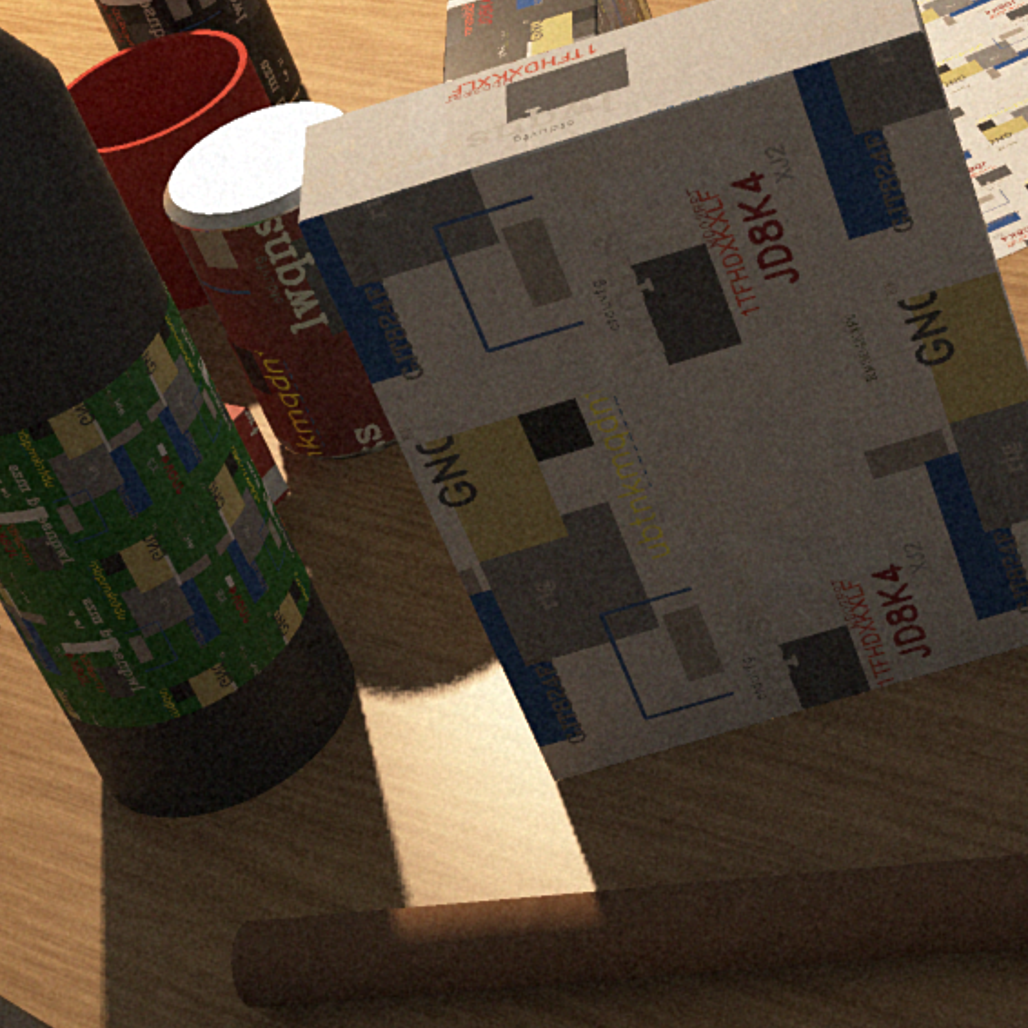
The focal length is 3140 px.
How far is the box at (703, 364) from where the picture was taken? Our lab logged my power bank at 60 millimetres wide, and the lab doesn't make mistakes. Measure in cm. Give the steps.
Actual size ≈ 17.3 cm
Edges: (410, 463), (1002, 282)
Size in pixels = √((1002 − 410)² + (463 − 282)²) = 619 px
Depth = focal length × actual size ÷ size in pixels = 3140 × 17.3 ÷ 619 = 87.8 cm
